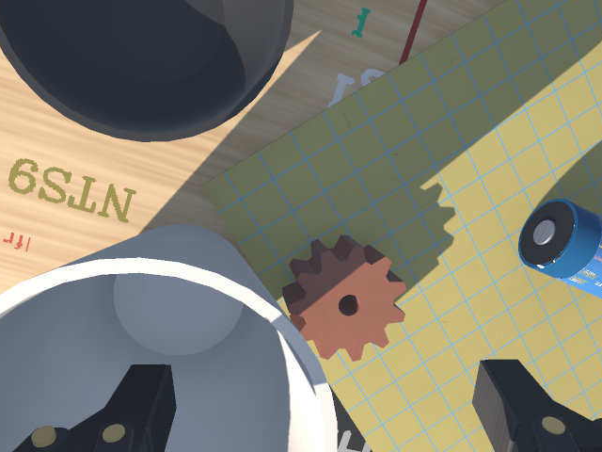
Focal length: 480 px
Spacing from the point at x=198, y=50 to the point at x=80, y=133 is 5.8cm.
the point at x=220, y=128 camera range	20cm
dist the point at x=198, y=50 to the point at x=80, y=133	5.8cm
